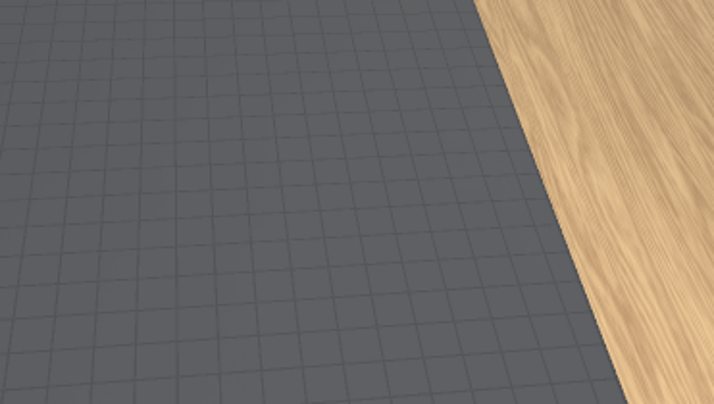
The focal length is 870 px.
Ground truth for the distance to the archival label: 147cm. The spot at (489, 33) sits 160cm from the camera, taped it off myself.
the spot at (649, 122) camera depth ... 147cm
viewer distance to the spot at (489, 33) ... 160cm
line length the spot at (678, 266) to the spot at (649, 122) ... 31cm
